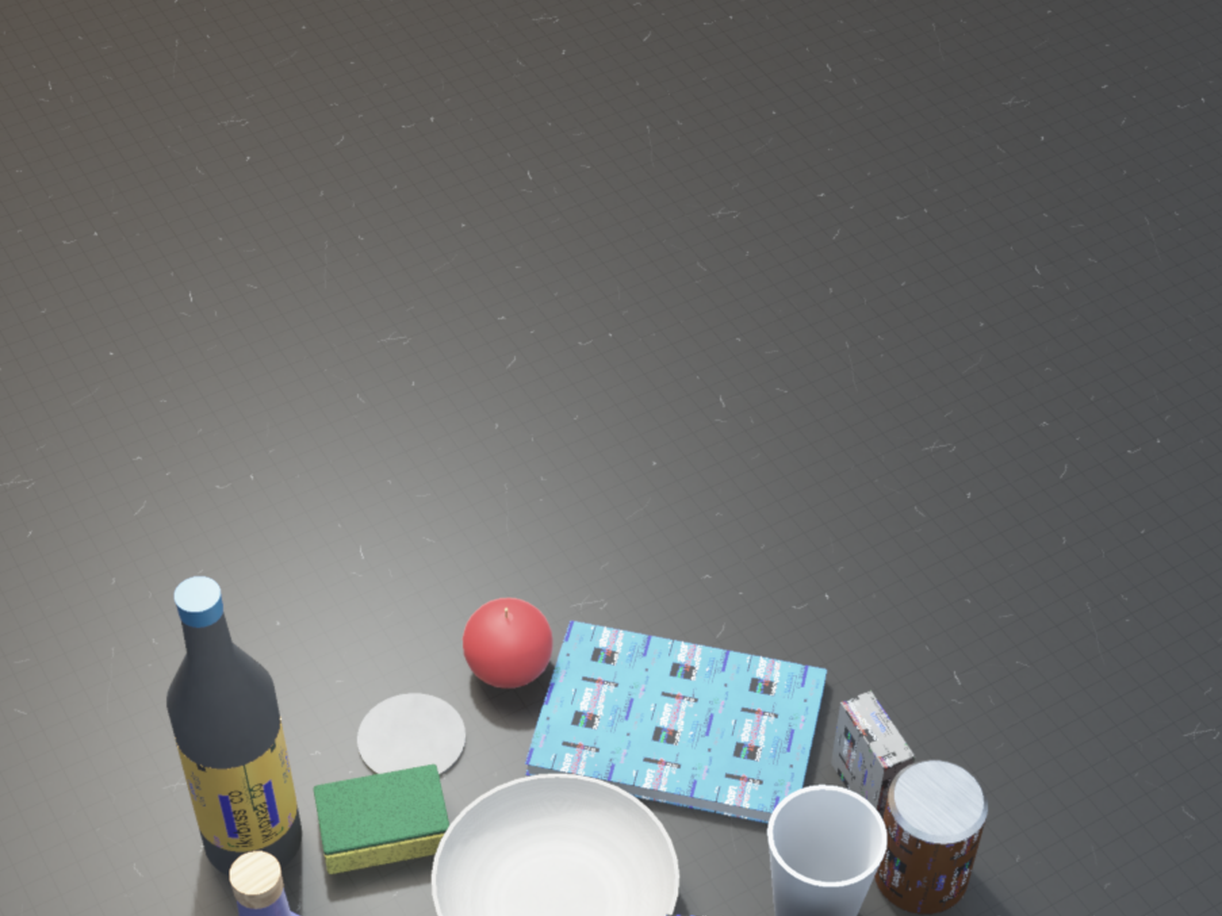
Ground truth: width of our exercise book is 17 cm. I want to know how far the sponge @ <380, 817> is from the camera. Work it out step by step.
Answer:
Physical span: about 9.5 cm
Edges: (321, 830), (444, 807)
Span in pixels = sqrt((444 - 321)^2 + (830 - 807)^2) = 125 px
Focal length: about 2090 px
Distance from the camera = focal length * physical span / span in pixels = 2090 * 9.5 / 125 = 158.8 cm
